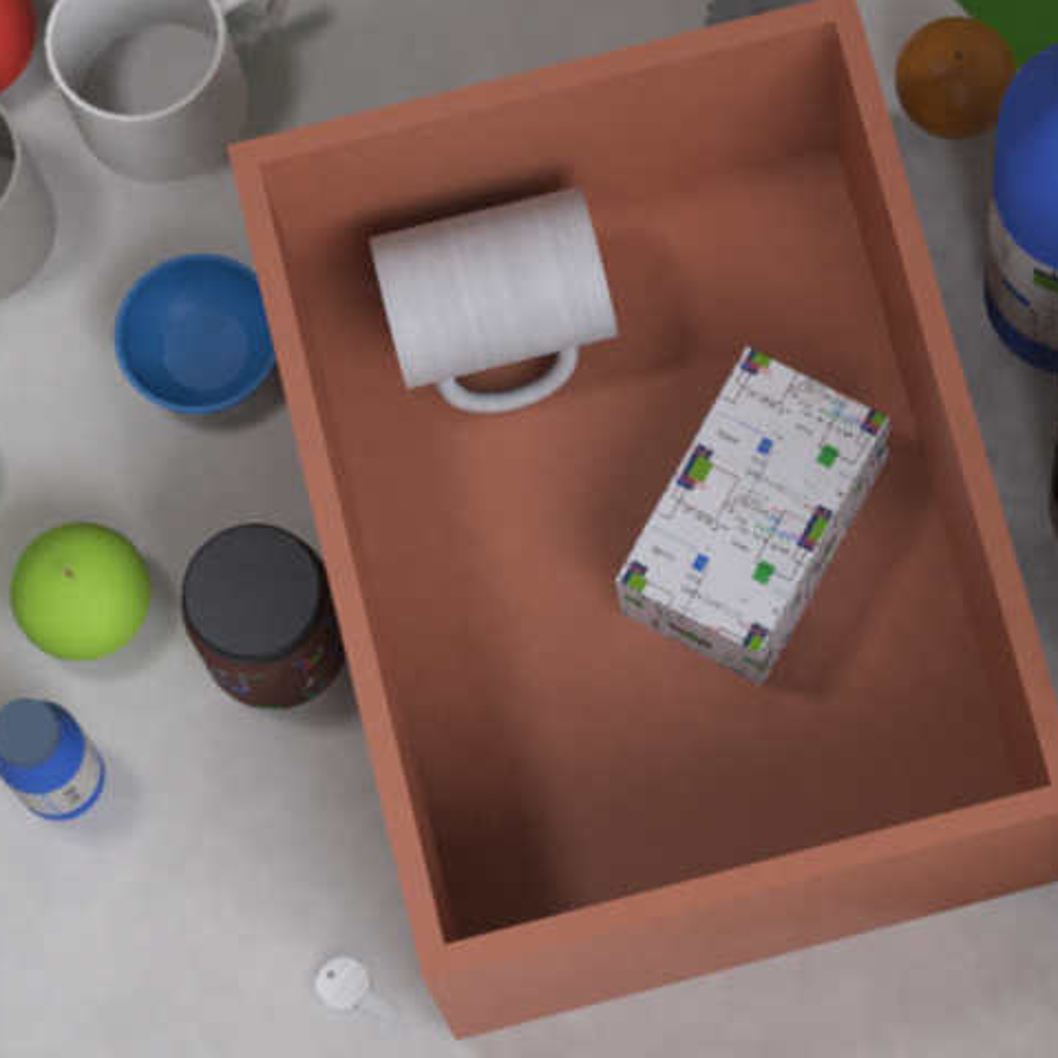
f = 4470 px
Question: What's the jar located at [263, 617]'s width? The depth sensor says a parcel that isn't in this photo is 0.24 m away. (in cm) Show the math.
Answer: Distance ≈ 207.1 cm
Endpoints: (188, 634), (332, 600)
Size in the image = √((332 - 188)² + (634 - 600)²) = 148 px
Actual size = distance · size in the image / focal length = 207.1 · 148 / 4470 = 6.9 cm
